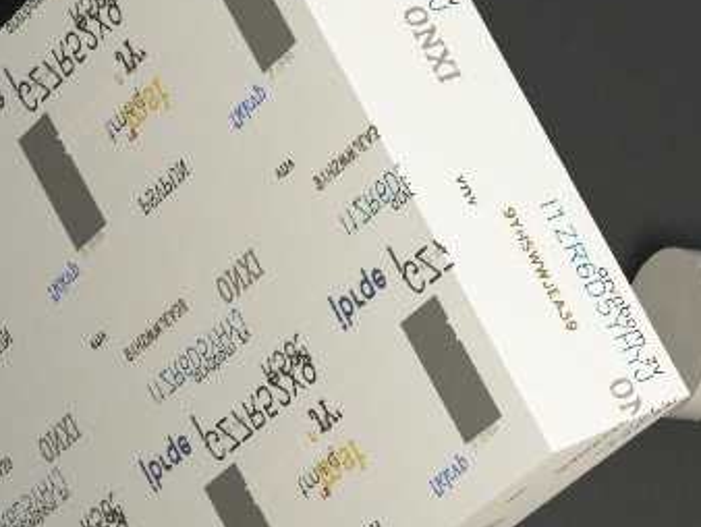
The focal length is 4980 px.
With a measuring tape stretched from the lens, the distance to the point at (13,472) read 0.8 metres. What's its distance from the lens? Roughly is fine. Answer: 0.8 metres.
